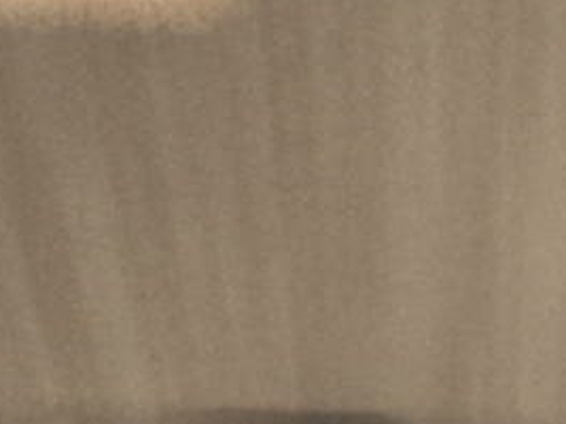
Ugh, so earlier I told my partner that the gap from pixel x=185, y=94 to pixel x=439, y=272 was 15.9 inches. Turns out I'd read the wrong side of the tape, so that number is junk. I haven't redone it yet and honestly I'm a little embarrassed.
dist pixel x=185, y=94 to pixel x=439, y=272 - 1.5 inches
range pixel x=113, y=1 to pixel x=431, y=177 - 1.7 inches
